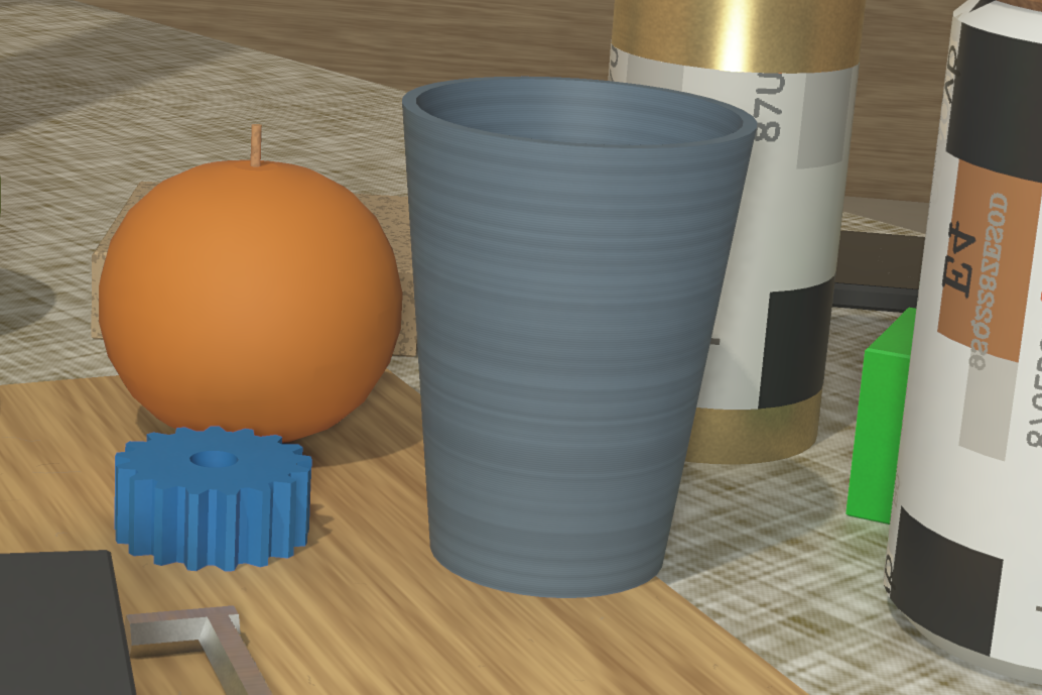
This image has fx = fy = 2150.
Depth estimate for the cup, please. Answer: Roughly 436 millimetres from the viewpoint.
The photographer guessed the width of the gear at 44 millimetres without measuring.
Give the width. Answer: Around 43 millimetres across.
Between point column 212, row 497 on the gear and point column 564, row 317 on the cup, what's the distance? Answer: Looks like 88 millimetres.
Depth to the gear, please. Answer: Maybe 463 millimetres.
